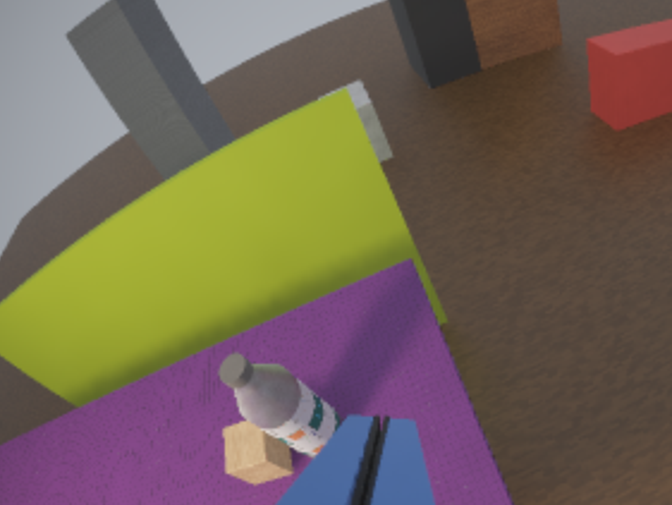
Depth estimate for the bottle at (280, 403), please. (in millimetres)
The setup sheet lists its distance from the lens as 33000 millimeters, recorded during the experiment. 33000 millimeters can't be right. It looks like about 388 millimeters.
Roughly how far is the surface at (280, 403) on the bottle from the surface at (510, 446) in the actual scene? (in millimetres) 781 millimeters
